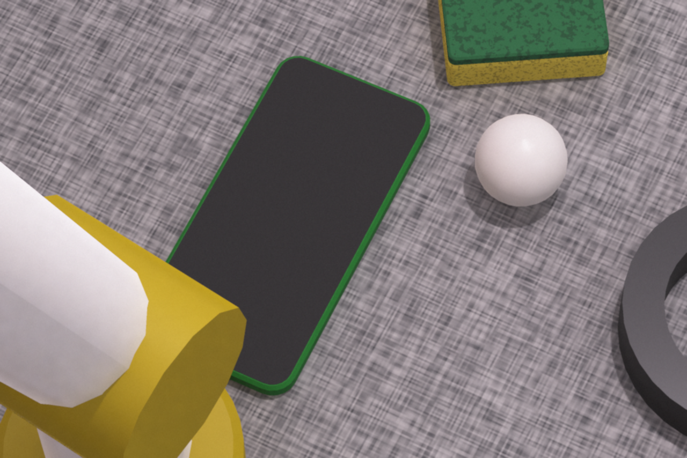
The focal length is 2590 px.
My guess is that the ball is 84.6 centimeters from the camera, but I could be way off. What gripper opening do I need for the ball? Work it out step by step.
Distance from the camera ≈ 110.2 cm
Edge pixels: (475, 160), (567, 160)
Size in the image = 567 - 475 = 92 px
Physical size = distance from the camera * size in the image / focal length = 110.2 * 92 / 2590 = 3.9 cm
